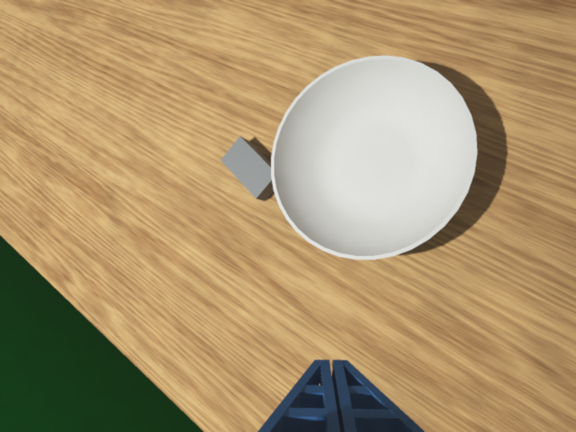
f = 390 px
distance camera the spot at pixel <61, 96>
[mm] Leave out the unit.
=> 563
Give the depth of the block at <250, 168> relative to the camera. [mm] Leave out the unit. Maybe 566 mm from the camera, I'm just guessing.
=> 394
